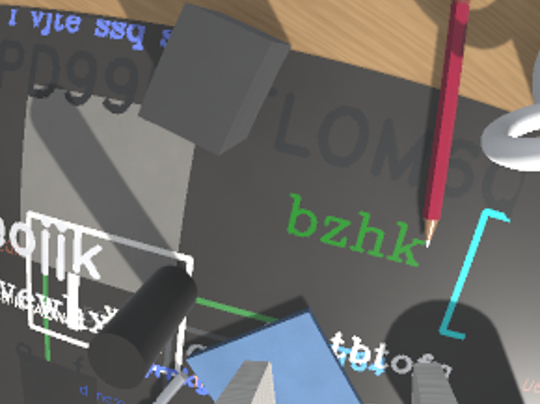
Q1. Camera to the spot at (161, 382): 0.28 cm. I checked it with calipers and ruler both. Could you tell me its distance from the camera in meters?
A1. 0.28 cm can't be right. It looks like about 0.284 m.

